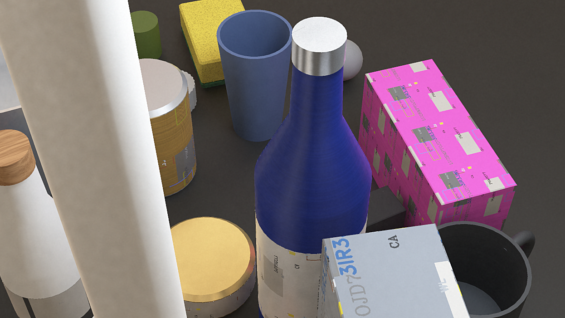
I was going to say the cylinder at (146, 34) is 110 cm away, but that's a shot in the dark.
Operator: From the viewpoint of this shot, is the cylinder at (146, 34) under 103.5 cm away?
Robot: yes
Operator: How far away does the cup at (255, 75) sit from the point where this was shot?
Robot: That's 73.9 cm.
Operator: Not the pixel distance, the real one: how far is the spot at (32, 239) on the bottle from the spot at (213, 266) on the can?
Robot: About 18.1 cm.
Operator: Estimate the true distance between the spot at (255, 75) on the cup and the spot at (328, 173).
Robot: 25.4 cm or so.
